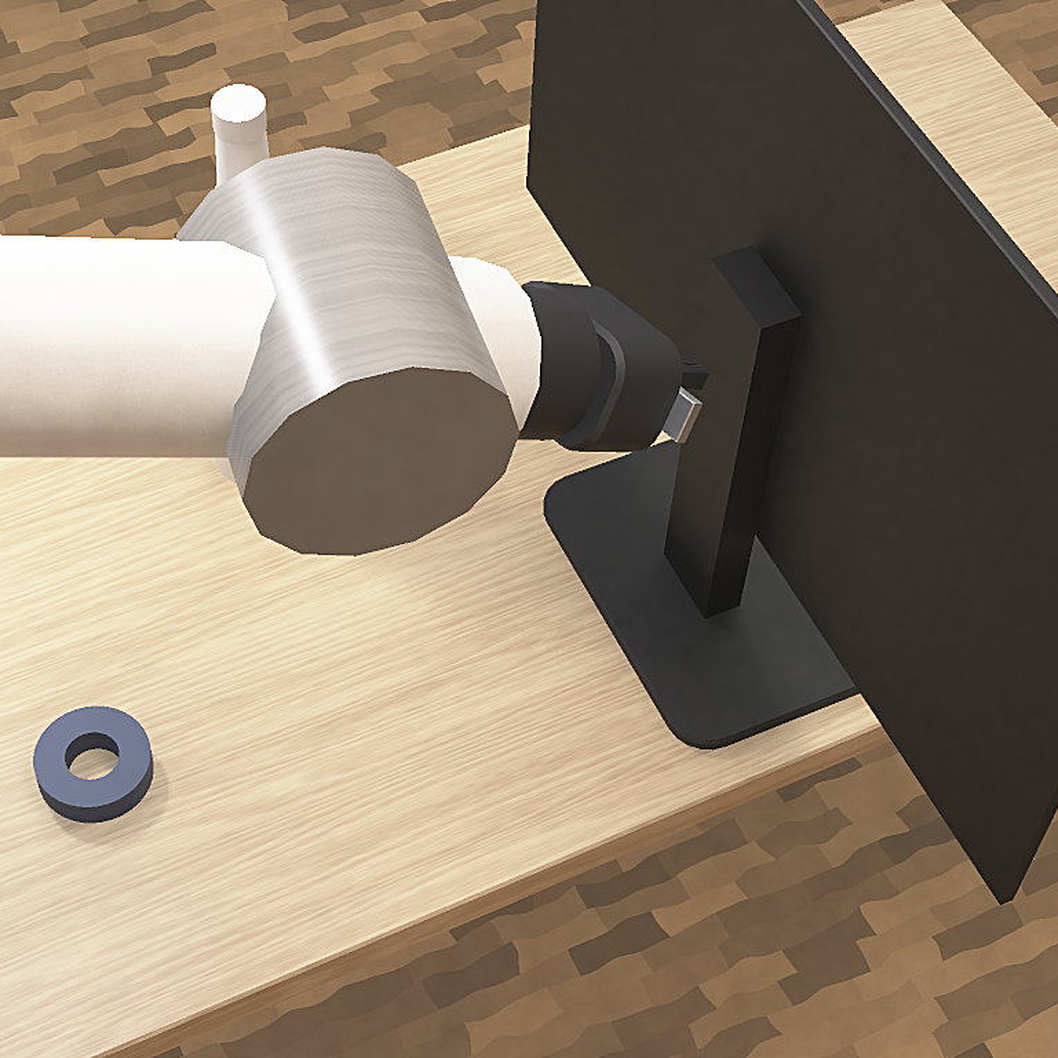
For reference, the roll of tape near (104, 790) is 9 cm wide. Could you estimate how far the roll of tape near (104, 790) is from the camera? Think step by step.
Real size ≈ 9.0 cm, as given
Opposite edges: (38, 779), (151, 748)
Apparent size = √((151 - 38)² + (779 - 748)²) = 117 px
Focal length ≈ 2170 px
Depth = focal length × real size / apparent size = 2170 × 9.0 / 117 = 166.9 cm
